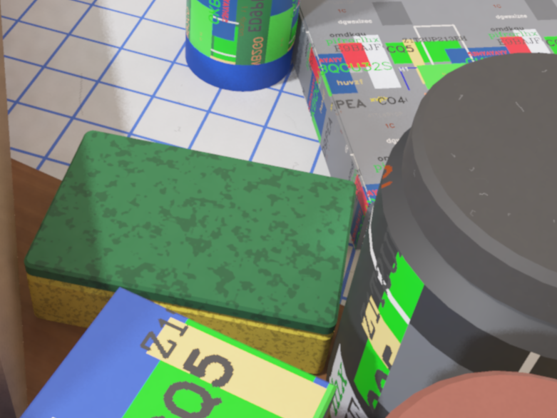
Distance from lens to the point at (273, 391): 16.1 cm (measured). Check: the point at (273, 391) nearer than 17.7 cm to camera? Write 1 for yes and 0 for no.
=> 1
